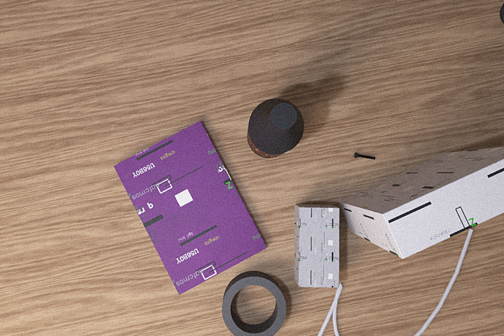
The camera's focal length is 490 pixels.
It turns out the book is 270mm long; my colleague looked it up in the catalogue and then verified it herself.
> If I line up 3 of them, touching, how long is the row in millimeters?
810 millimetres.
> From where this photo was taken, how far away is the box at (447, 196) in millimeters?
650 millimetres.
